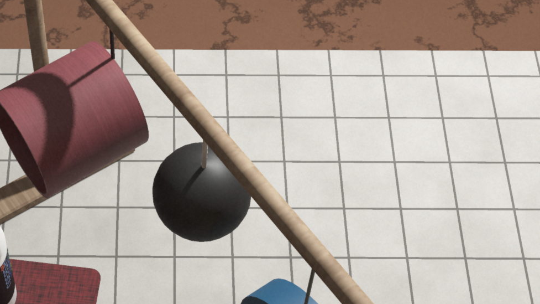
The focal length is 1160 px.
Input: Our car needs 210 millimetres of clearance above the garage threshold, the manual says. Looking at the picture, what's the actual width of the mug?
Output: roughly 81 millimetres
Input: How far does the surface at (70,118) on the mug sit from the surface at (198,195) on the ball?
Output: roughly 108 millimetres
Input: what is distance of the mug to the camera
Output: roughly 787 millimetres
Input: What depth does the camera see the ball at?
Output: roughly 747 millimetres
